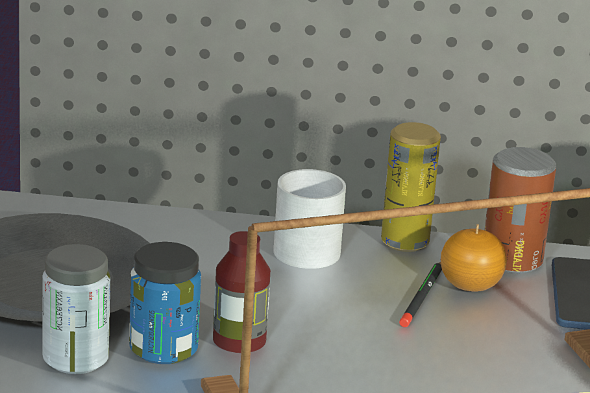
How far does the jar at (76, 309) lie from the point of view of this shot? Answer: The depth of the jar at (76, 309) is 1.79 metres.
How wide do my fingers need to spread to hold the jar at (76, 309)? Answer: The width across the jar at (76, 309) works out to 0.06 metres.
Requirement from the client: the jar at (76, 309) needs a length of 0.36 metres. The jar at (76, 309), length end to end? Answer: Along its longest axis, the jar at (76, 309) measures 0.12 metres.
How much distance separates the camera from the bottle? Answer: The bottle is at a depth of 1.85 metres.
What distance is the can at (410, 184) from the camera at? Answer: The camera is separated from the can at (410, 184) by 2.04 metres.
